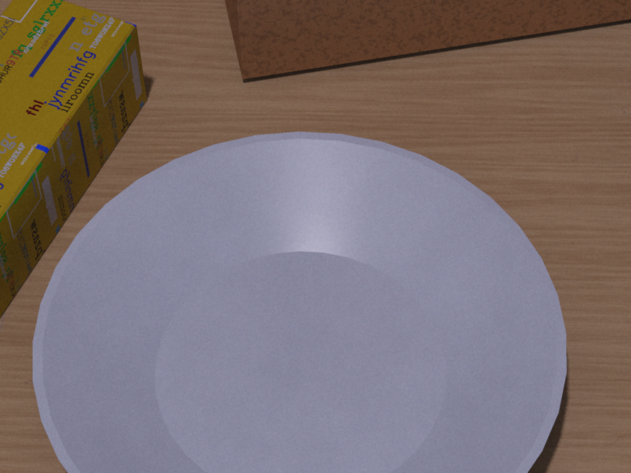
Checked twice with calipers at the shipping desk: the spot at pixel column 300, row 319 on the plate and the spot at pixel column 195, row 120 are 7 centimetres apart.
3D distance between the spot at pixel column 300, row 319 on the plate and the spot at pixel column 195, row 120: 7 centimetres
